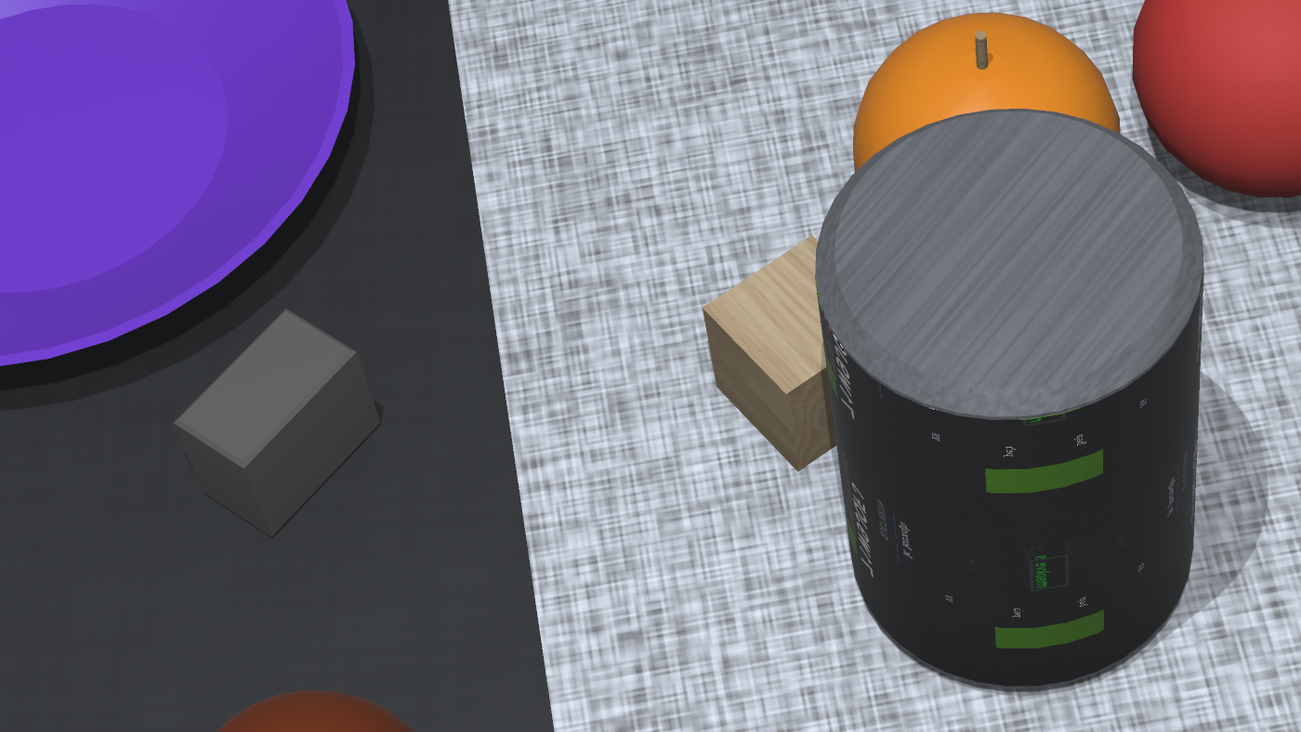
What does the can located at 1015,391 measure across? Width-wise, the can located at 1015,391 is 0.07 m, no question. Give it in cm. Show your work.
True span ≈ 7.0 cm, as given
No estimate is needed, so the answer is 7.0 cm.
